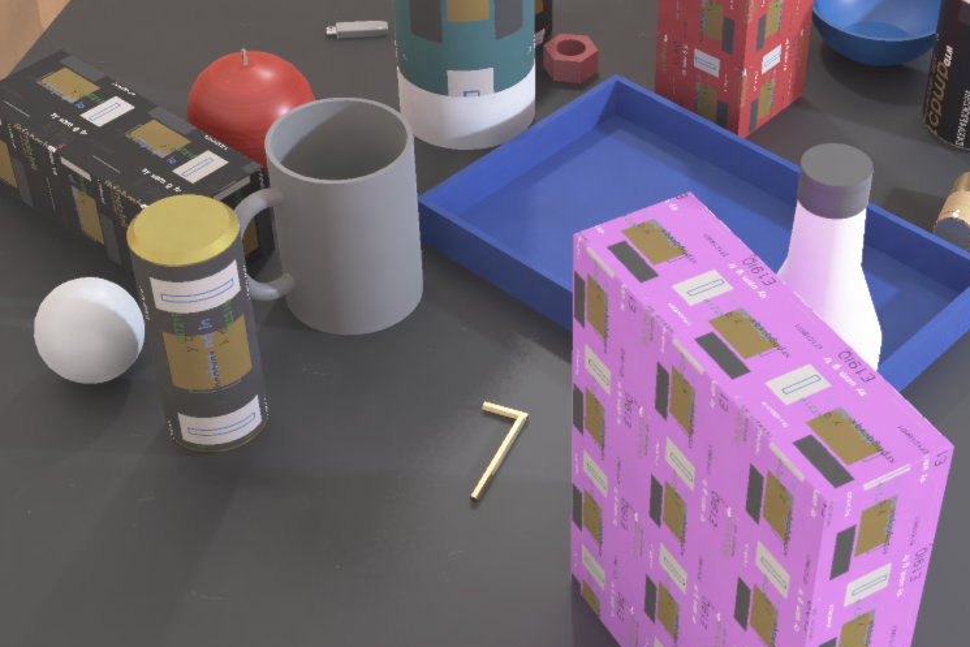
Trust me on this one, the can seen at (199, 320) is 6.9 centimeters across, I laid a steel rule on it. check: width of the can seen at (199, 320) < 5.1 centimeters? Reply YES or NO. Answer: NO.
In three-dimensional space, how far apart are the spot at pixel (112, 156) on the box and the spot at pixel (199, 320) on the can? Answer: In the real scene, the spot at pixel (112, 156) on the box and the spot at pixel (199, 320) on the can are separated by 26.1 centimeters, point to point.
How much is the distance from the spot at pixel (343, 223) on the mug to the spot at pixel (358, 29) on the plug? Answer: The segment joining the spot at pixel (343, 223) on the mug and the spot at pixel (358, 29) on the plug has a length of 41.9 centimeters.
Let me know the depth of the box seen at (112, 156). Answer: Along the camera's viewing axis, the box seen at (112, 156) is 132.6 centimeters out.
